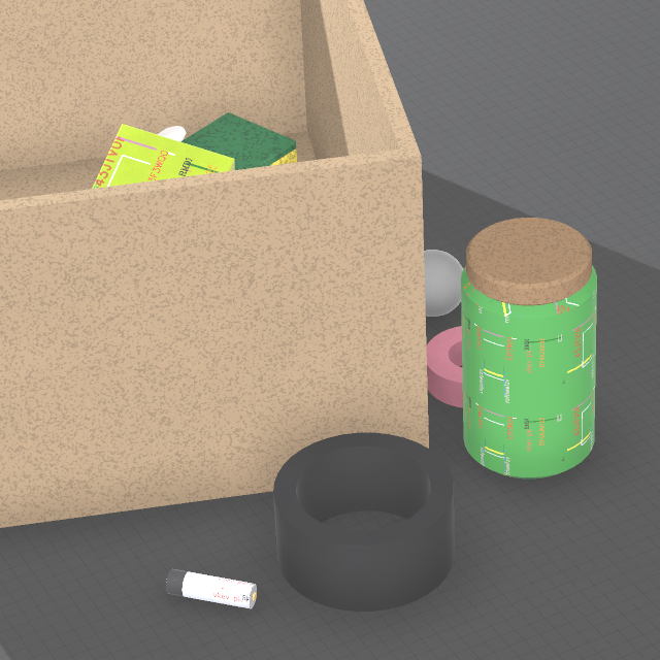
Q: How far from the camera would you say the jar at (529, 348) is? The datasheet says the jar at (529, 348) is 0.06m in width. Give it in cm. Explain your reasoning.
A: True span = 6.0 cm (given)
Opposite edges: (462, 348), (595, 348)
Span in the image = 595 - 462 = 133 px
Focal length ≈ 2830 px
Depth = focal length * true span / span in the image = 2830 * 6.0 / 133 = 127.7 cm
